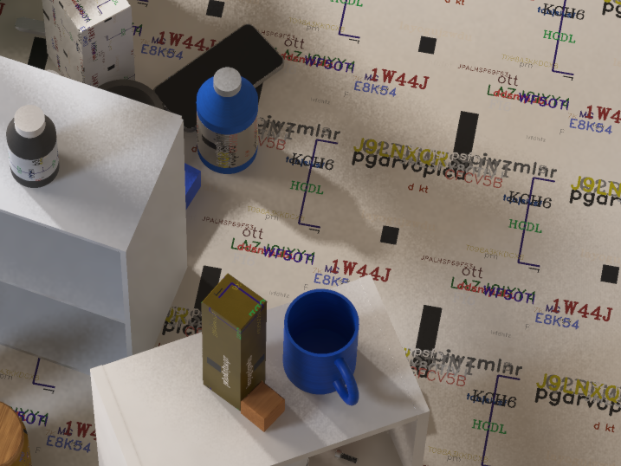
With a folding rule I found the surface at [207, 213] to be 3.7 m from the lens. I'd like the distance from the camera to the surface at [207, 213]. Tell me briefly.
The surface at [207, 213] has a depth from the camera of 3.7 m.

